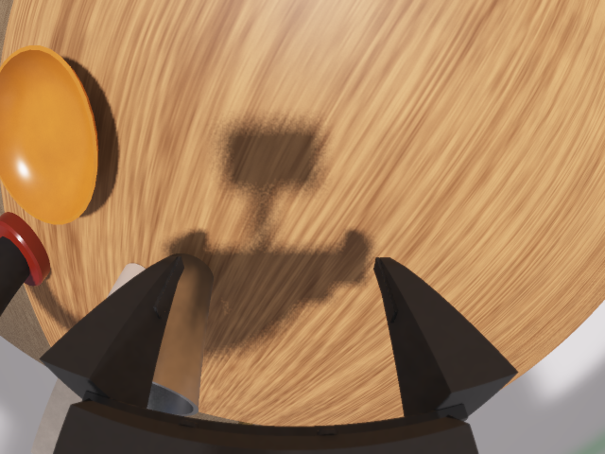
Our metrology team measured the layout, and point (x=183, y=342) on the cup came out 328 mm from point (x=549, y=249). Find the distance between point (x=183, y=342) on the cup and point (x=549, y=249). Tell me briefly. 328 mm, as you mentioned.
